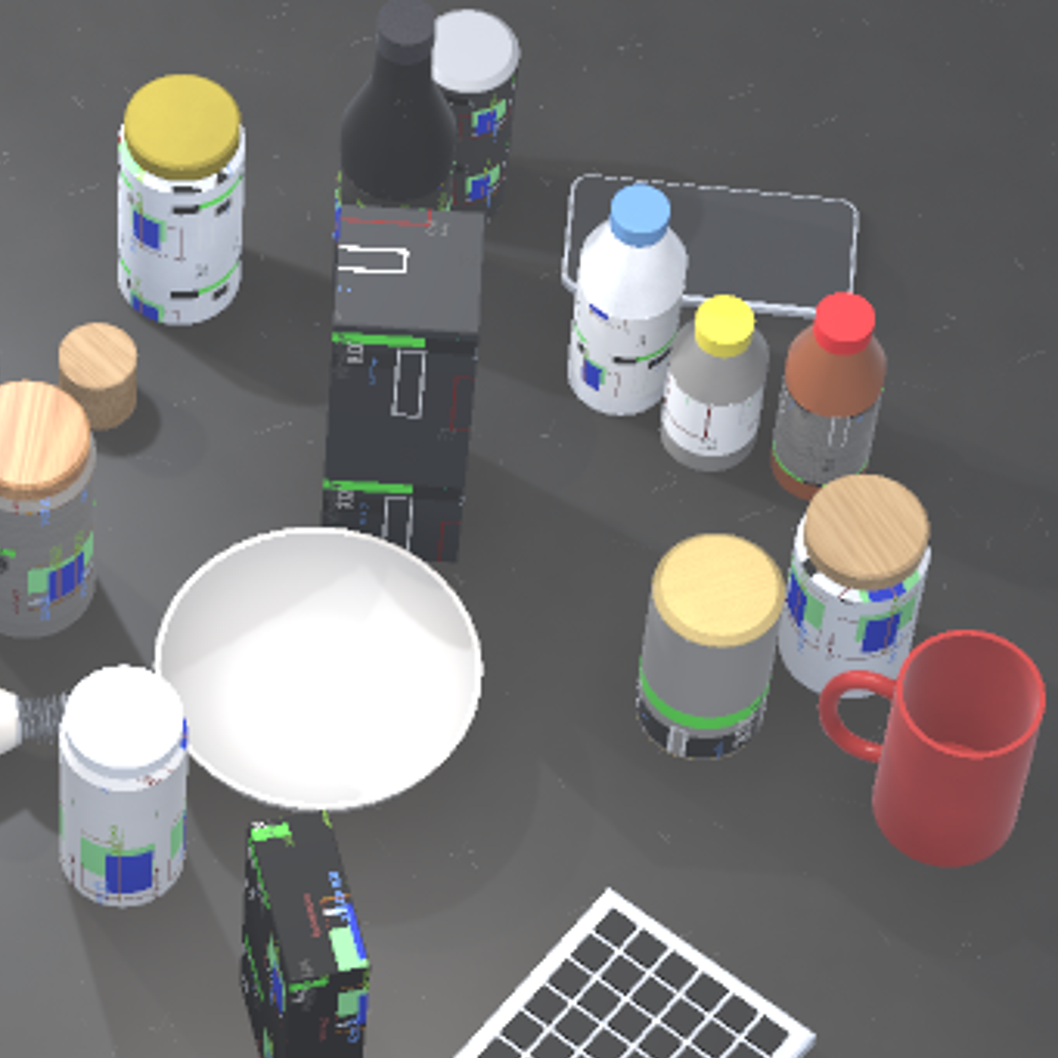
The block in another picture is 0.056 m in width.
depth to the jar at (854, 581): 3.24 m
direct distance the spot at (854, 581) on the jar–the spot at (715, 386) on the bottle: 0.16 m
